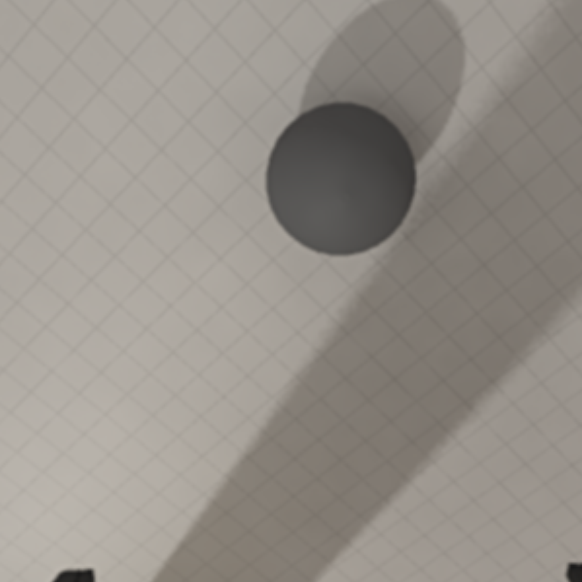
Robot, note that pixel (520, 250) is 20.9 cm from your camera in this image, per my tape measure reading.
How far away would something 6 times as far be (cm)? 125.4 cm
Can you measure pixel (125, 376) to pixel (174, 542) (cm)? 7.3 cm
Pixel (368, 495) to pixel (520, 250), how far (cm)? 10.5 cm
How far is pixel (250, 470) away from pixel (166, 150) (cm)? 11.7 cm
